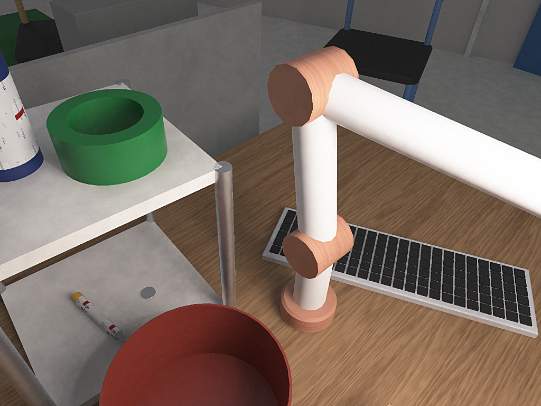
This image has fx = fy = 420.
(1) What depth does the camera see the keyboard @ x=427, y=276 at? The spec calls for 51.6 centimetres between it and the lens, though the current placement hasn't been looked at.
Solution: About 68.9 centimetres.
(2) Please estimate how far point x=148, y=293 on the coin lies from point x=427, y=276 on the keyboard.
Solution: About 44.7 centimetres.
